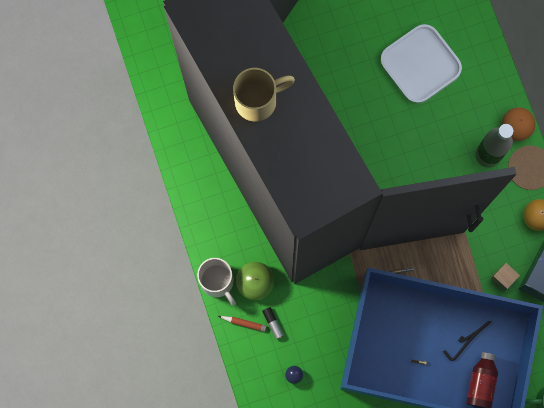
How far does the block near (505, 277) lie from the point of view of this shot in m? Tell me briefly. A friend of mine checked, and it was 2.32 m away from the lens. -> I'll go with the given 2.32 m.
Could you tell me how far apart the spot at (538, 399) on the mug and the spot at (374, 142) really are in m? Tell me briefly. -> Straight line: 0.56 m.
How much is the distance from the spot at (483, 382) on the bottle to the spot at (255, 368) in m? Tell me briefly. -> Straight line: 0.41 m.
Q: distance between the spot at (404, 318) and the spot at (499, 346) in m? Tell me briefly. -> It comes to 0.18 m.
